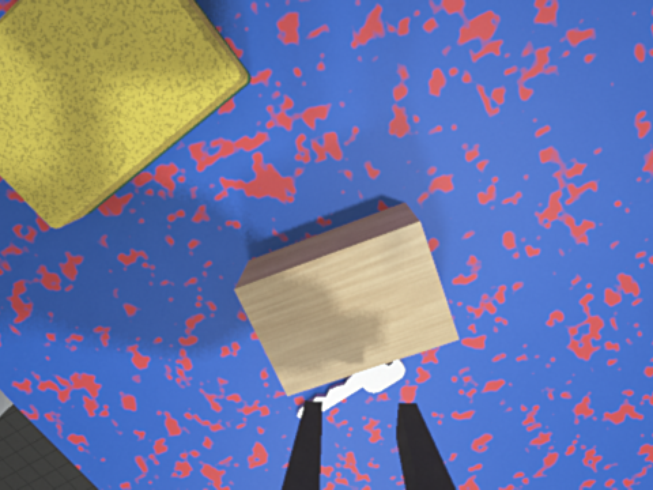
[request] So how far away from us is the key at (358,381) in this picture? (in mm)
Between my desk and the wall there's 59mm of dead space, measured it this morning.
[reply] 193
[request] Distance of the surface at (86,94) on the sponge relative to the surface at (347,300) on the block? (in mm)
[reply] 108
